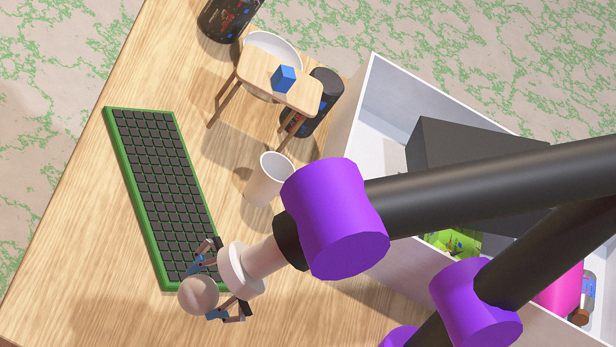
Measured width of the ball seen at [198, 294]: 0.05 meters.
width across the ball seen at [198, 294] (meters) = 0.05
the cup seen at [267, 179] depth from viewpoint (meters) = 2.46
